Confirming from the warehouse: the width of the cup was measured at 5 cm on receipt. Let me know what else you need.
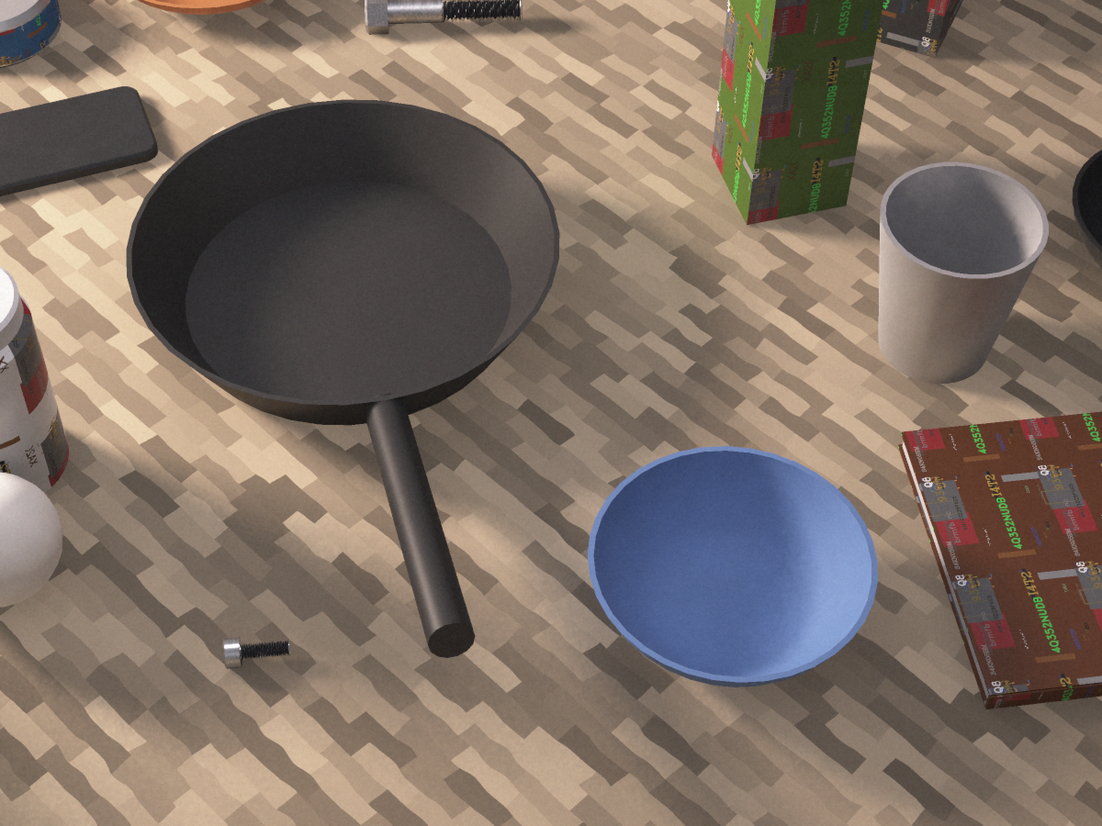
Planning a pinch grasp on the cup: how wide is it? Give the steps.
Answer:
Actual size = 5.0 cm, as given
Answer: 5.0 cm
